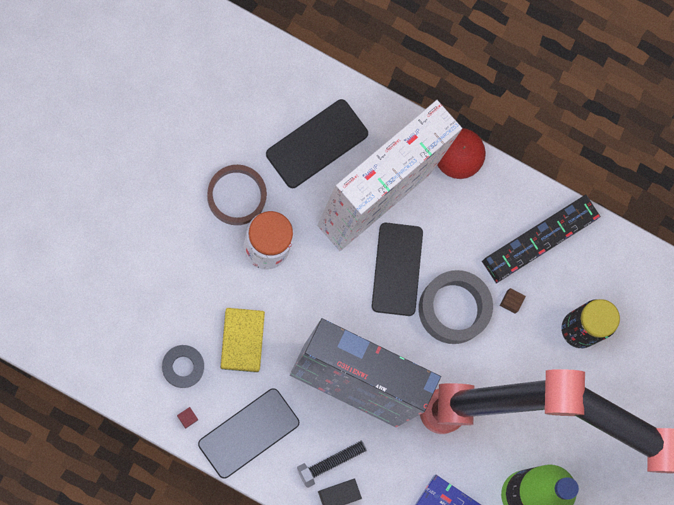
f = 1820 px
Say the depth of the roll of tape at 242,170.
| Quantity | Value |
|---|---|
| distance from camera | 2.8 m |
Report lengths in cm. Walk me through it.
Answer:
Depth: about 280.0 cm (your figure)
Answer: 280.0 cm
